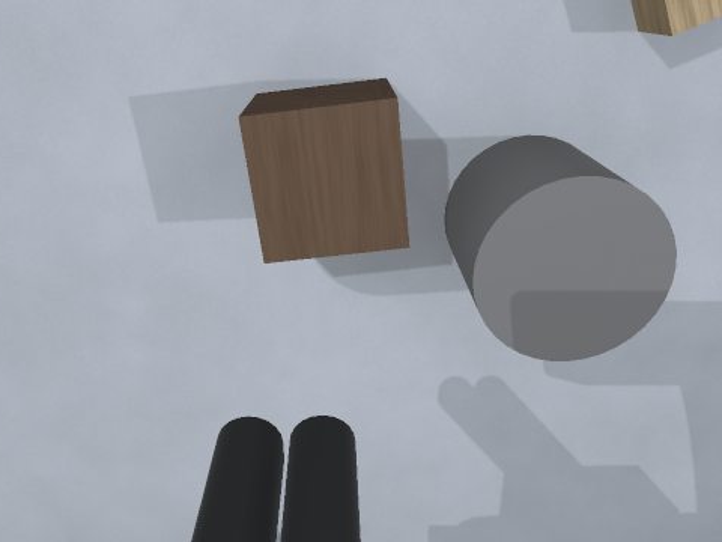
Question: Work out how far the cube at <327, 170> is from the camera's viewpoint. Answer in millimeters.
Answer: 163mm.

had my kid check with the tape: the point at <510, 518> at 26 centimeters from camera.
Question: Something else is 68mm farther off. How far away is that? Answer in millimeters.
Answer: 328mm.

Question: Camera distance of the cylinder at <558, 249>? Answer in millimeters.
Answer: 163mm.

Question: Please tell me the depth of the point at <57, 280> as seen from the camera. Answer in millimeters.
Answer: 213mm.

